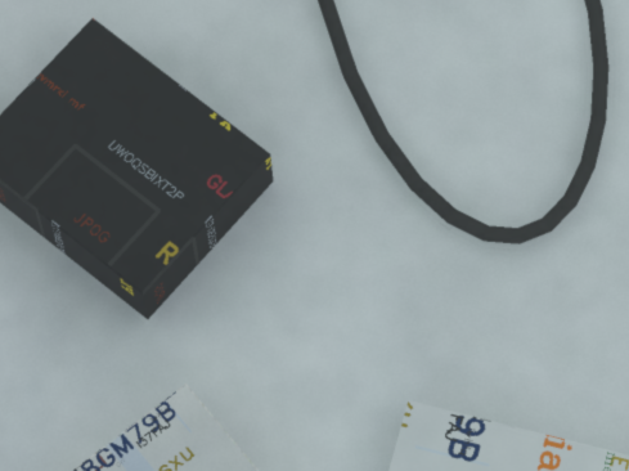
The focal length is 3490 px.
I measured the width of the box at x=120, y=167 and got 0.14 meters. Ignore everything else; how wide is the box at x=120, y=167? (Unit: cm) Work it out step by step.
True size = 14.0 cm (given)
No estimate is needed, so the answer is 14.0 cm.
